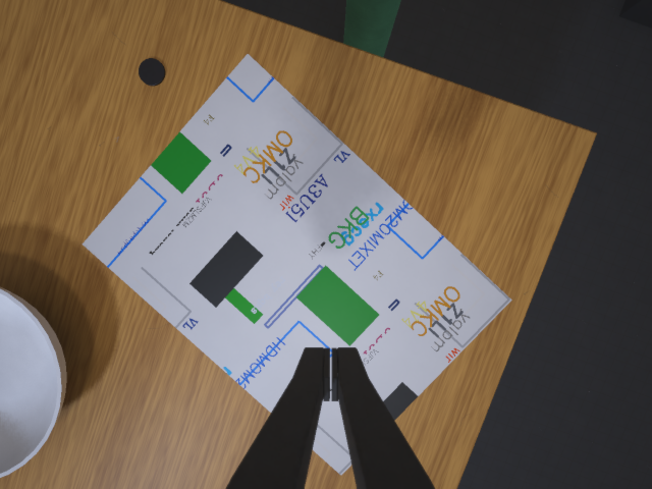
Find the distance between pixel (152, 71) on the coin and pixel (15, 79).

In the real scene, pixel (152, 71) on the coin and pixel (15, 79) are separated by 115 mm, point to point.

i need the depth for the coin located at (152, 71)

The distance between the lens and the coin located at (152, 71) is 246 mm.

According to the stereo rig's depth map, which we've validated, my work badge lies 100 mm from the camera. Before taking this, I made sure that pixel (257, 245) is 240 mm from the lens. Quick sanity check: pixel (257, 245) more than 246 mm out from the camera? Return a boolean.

False

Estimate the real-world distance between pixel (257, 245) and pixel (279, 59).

Taking depth into account, pixel (257, 245) and pixel (279, 59) are 143 mm apart.

